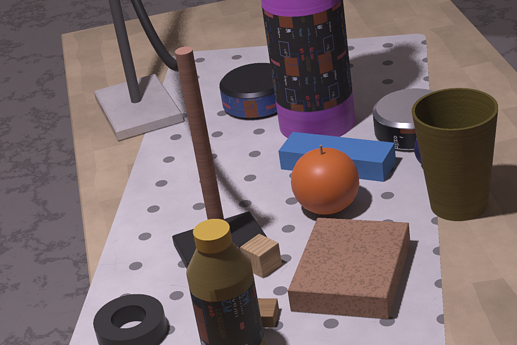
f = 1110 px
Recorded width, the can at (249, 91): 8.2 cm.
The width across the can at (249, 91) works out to 8.2 cm.
